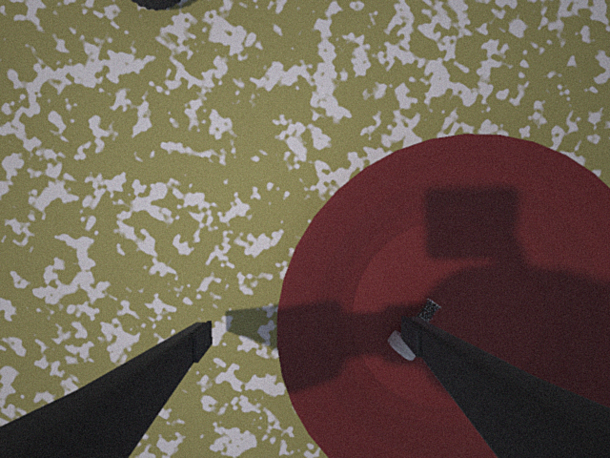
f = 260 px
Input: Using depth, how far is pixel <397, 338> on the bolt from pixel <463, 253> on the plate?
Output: Looks like 0.06 meters.
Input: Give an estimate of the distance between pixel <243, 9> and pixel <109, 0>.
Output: My estimate is 0.073 meters.
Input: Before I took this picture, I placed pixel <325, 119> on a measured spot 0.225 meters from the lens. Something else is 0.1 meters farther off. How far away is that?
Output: It works out to 0.325 meters.
